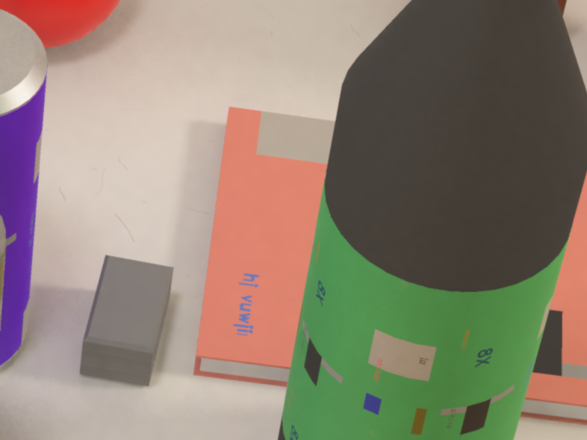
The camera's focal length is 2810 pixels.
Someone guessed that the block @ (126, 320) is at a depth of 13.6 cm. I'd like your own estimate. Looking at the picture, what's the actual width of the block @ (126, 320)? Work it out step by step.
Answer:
Depth: about 96.3 cm
Edges: (90, 312), (162, 329)
Size in pixels = sqrt((162 - 90)^2 + (329 - 312)^2) = 74 px
Actual size = depth * size in pixels / focal length = 96.3 * 74 / 2810 = 2.5 cm
